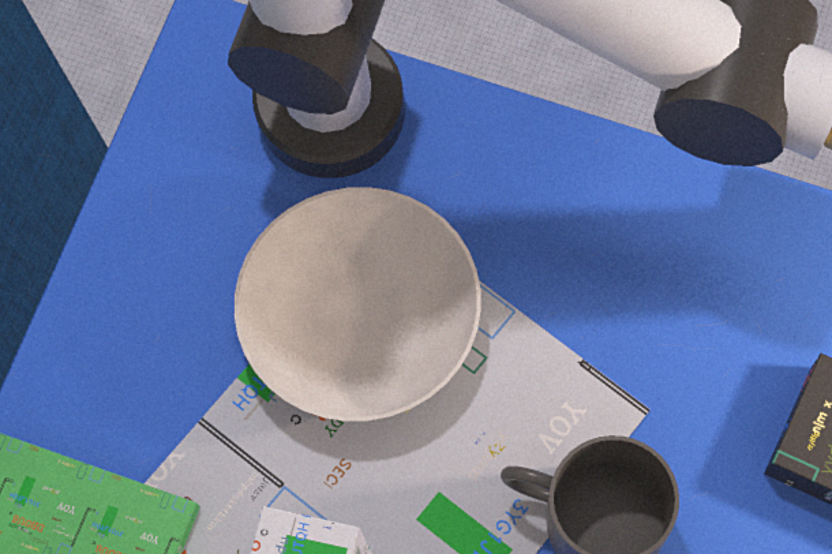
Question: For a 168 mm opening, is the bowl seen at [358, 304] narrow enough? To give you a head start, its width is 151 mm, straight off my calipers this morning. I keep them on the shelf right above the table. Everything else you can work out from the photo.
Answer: yes

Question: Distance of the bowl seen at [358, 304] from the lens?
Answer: ~983 mm

